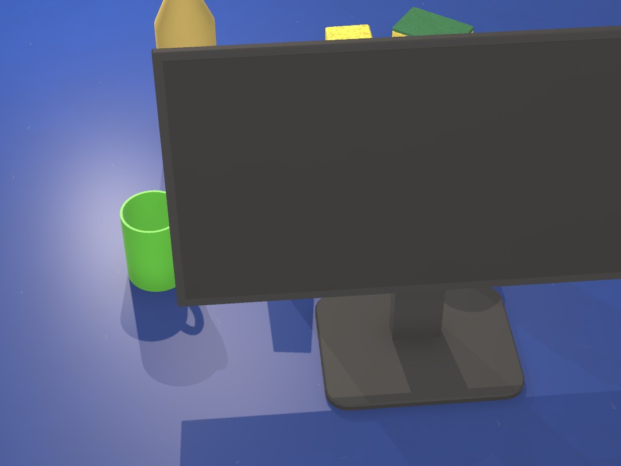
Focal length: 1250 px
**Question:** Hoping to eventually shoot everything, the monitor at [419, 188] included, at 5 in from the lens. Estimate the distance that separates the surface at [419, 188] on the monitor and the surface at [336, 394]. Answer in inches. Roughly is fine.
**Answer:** 10 in

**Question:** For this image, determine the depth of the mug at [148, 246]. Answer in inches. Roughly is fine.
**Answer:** 56 in

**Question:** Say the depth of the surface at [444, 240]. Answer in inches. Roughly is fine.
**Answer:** 51 in

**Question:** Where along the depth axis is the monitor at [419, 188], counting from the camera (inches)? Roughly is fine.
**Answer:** 49 in

